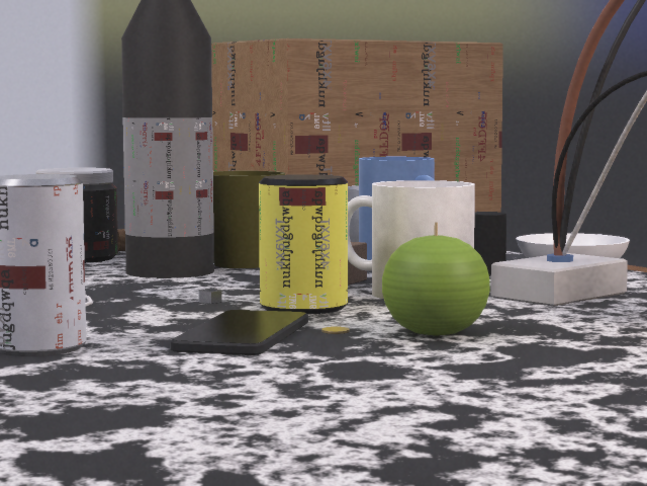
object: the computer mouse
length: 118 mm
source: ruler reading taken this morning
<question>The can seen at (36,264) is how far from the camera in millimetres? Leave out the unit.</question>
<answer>939</answer>
